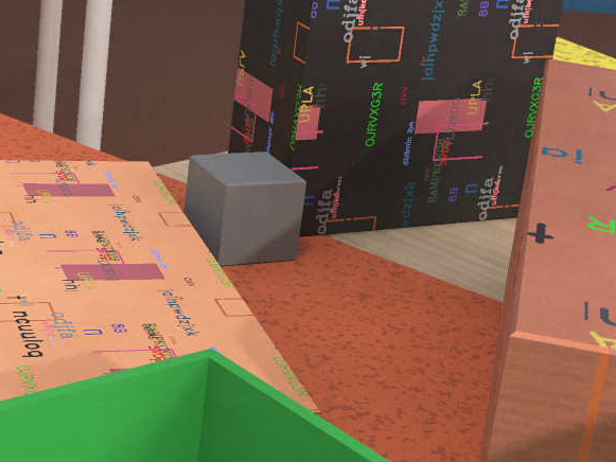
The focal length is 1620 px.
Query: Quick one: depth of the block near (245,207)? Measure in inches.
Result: Its depth is about 17.3 in.
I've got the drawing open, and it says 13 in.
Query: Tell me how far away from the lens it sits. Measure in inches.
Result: The stated value is 13 in.
